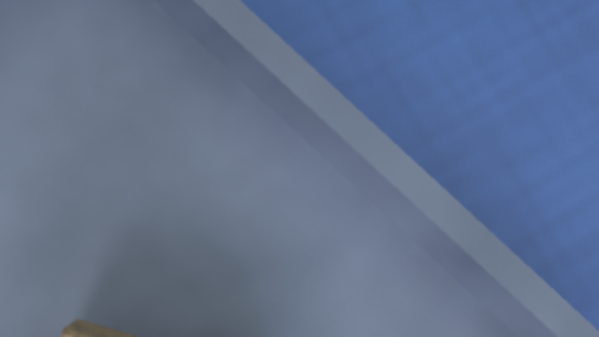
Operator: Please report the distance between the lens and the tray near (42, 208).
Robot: 128 millimetres
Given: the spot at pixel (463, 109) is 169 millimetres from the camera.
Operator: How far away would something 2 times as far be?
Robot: 338 millimetres
